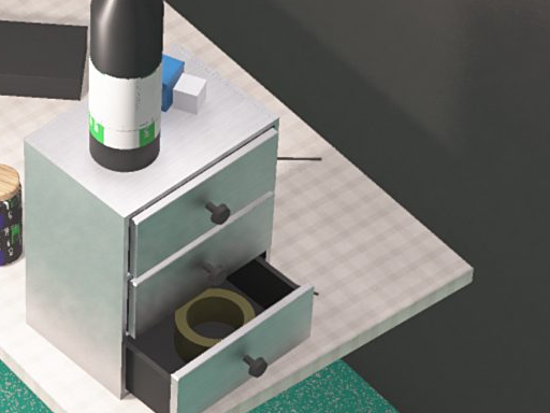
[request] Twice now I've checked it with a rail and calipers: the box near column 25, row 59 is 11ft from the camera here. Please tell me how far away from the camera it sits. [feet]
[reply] 11ft
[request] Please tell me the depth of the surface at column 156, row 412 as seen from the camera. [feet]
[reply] ~10ft
